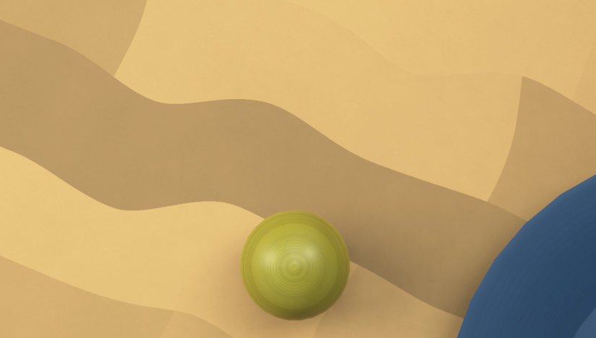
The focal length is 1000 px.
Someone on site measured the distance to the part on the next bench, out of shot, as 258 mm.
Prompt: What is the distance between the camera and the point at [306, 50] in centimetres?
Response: 34.9 centimeters

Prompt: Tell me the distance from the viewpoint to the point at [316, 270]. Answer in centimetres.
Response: 31 centimeters

